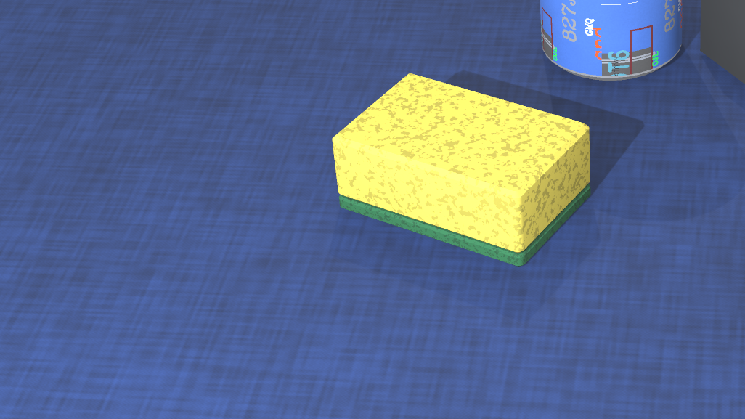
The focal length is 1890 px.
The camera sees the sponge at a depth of 75.5 centimetres.
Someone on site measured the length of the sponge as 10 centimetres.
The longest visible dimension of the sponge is 10 centimetres.
